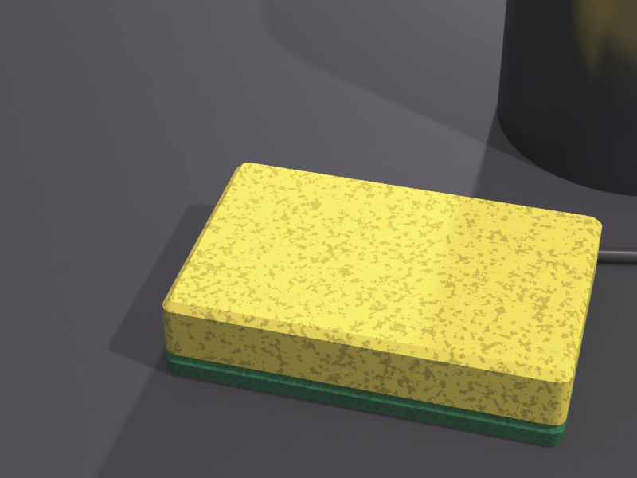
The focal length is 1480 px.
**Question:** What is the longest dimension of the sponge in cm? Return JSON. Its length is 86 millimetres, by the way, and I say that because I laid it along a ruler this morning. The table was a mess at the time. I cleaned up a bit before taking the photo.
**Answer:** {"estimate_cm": 8.6}

